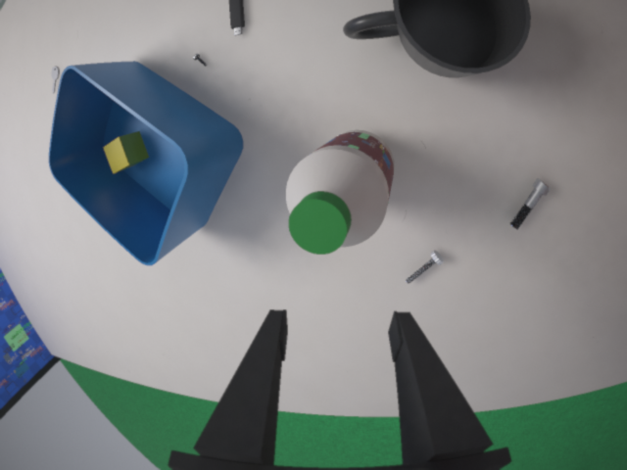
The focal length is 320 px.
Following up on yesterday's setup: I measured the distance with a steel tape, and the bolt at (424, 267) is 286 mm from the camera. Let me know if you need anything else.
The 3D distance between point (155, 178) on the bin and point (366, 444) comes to 2186 mm.
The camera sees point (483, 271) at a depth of 280 mm.
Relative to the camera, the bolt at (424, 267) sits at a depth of 286 mm.
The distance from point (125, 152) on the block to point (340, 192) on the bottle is 259 mm.
